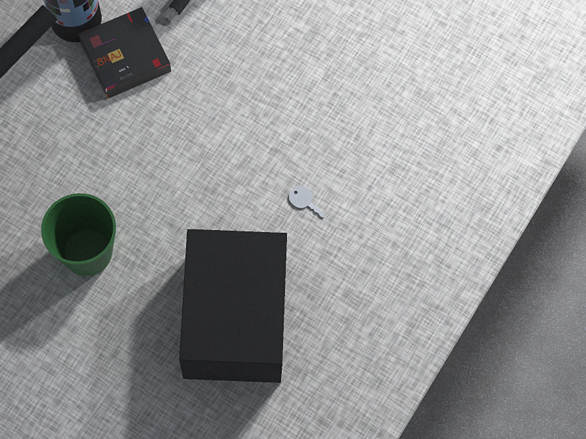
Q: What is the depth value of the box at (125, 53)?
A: Approximately 1.61 m.
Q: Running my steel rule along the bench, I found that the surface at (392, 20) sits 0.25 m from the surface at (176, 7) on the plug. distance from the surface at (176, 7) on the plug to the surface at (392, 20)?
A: 0.25 m.
